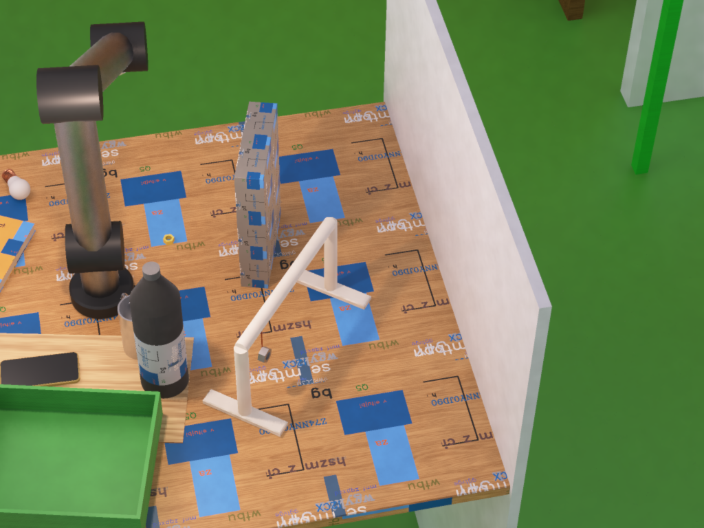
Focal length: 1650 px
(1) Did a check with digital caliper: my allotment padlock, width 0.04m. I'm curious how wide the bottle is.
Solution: It measures about 0.09m.
